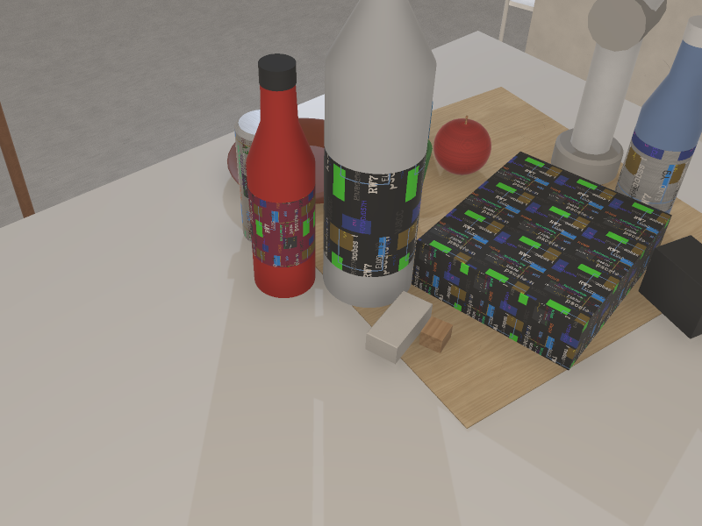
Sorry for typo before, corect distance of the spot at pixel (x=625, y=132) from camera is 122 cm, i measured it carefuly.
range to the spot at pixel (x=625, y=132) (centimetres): 122
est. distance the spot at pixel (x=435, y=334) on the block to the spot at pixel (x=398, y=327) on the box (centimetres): 4
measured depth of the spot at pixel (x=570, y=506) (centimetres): 73
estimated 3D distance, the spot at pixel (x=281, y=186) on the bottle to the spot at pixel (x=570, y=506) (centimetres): 43
